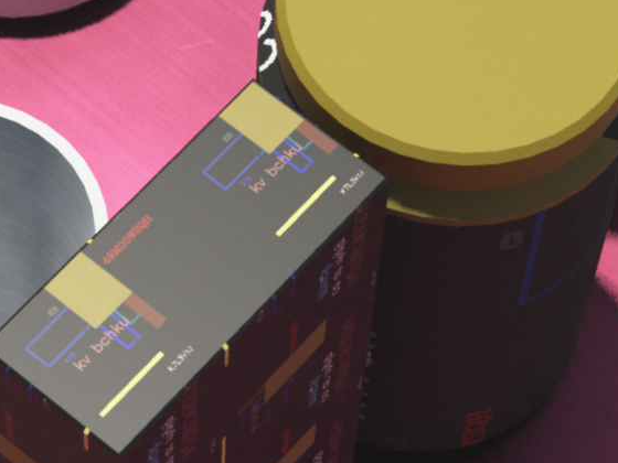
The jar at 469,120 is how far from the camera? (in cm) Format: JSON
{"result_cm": 62}
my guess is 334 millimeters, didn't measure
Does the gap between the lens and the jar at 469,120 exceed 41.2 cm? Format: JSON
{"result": true}
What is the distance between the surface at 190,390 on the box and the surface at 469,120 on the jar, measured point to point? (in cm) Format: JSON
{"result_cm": 10.2}
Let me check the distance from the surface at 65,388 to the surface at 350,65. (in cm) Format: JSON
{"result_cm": 11.3}
